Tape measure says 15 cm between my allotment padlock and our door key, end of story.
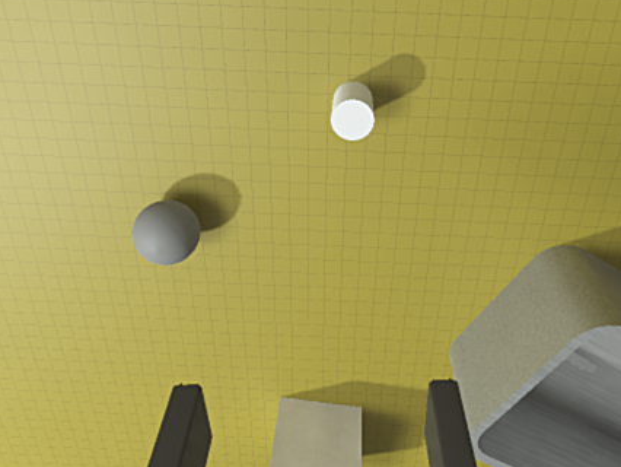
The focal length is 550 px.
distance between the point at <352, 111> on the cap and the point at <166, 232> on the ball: 11.2 cm.
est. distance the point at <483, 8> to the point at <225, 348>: 25.5 cm.
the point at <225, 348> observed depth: 36.6 cm.
